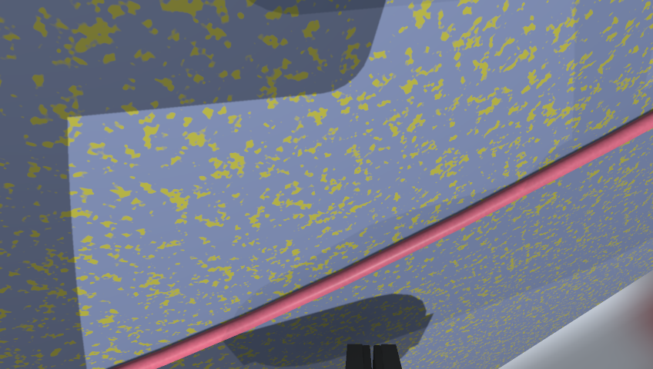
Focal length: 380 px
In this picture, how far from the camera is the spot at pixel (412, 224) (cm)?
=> The camera is 9.1 cm from the spot at pixel (412, 224).
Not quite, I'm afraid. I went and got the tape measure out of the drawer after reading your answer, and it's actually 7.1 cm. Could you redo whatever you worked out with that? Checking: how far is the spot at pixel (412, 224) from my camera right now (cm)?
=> It's 7.1 cm.
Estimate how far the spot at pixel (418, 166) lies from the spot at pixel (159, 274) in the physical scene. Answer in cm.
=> I get 4.2 cm.
